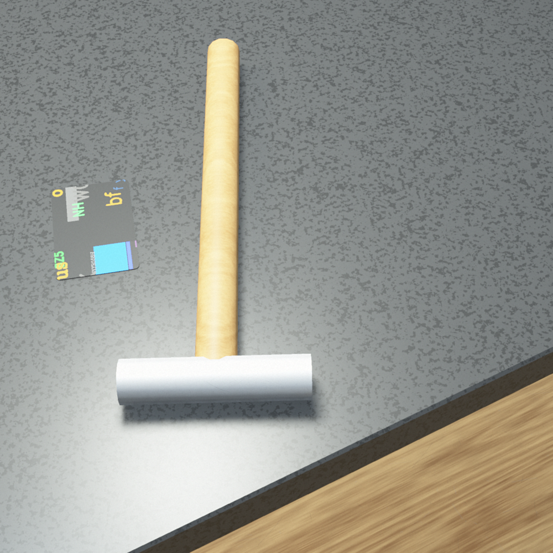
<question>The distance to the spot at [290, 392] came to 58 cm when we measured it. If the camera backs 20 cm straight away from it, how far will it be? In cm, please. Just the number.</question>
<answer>78</answer>
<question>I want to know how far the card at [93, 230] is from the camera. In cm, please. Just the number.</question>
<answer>68.9</answer>
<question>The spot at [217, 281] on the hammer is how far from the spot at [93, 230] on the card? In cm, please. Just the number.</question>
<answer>11.4</answer>
